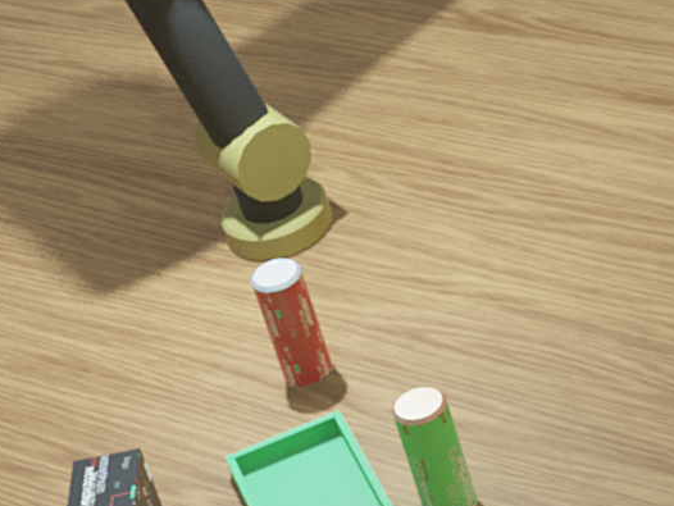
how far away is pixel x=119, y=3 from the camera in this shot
It's about 3.92 metres away.
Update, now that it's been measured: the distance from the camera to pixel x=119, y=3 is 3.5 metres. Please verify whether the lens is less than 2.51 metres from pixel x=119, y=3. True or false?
False.
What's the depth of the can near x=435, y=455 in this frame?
2.55 metres.
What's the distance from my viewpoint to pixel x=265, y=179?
2.94 metres from the camera.
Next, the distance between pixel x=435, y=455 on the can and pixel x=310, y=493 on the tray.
Straight line: 0.17 metres.
